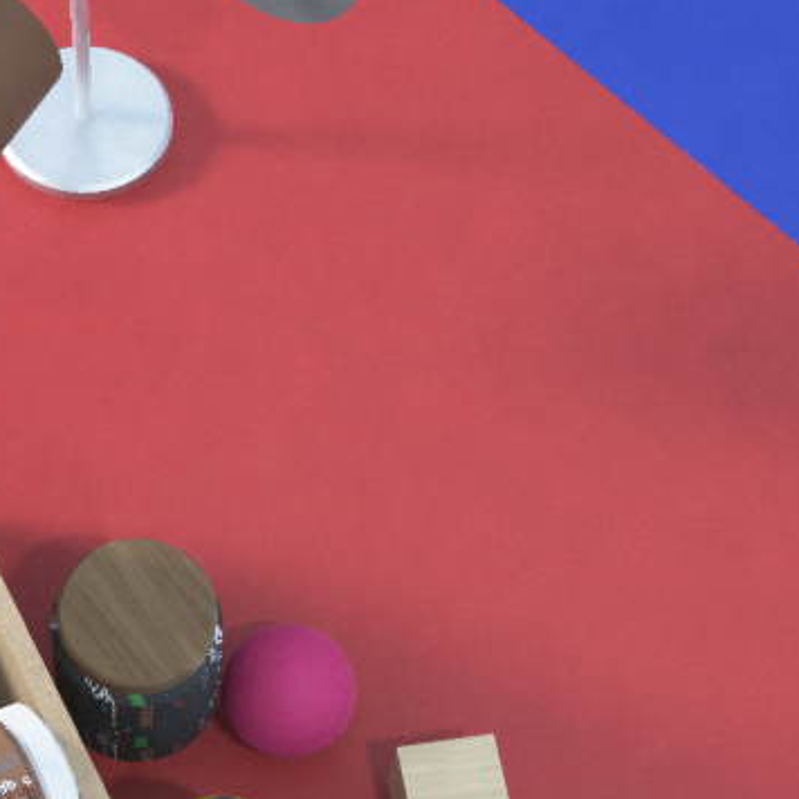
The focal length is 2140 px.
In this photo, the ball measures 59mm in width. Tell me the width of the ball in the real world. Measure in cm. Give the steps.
Physical size = 5.9 cm (given)
No estimate is needed, so the answer is 5.9 cm.
